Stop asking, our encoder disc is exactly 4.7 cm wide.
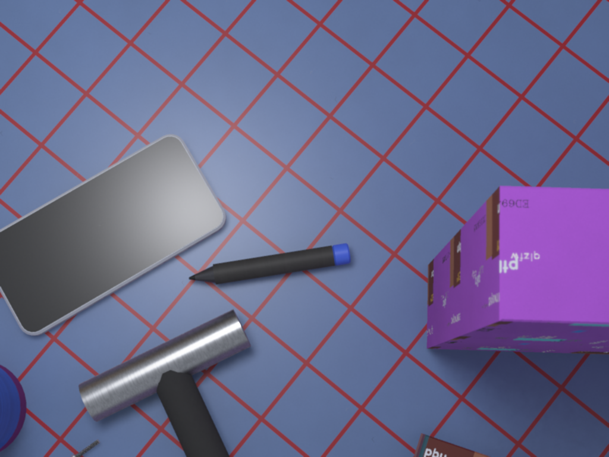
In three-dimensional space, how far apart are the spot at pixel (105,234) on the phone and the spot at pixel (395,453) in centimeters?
Approximately 23.9 cm.
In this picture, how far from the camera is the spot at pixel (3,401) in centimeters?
Close to 64.3 cm.
